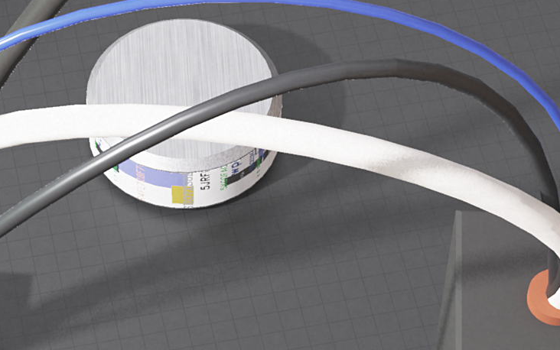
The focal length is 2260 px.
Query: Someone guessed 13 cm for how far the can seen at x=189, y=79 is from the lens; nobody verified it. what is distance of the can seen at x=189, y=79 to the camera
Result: 98 cm
